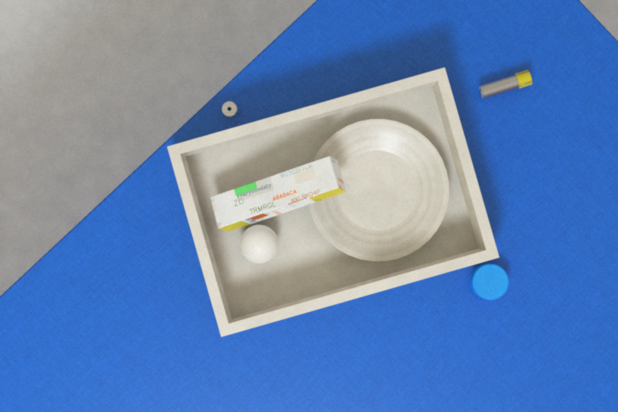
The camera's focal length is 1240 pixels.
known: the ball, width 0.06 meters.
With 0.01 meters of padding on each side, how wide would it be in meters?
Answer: 0.08 meters.
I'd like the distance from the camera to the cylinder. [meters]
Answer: Roughly 1.98 meters.
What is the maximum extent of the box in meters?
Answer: Roughly 0.21 meters.
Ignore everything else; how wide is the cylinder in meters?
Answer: Roughly 0.06 meters.
